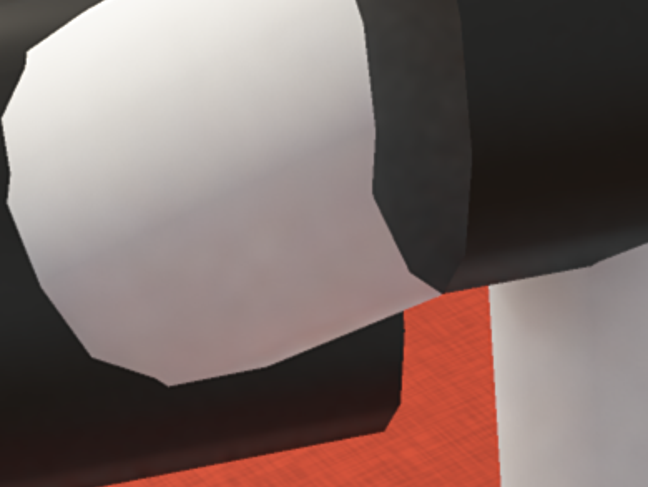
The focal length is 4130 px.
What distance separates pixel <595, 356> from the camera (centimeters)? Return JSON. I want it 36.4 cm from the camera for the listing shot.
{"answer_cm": 69}

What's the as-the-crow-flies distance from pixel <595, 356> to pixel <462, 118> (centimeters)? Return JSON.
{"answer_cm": 6.7}

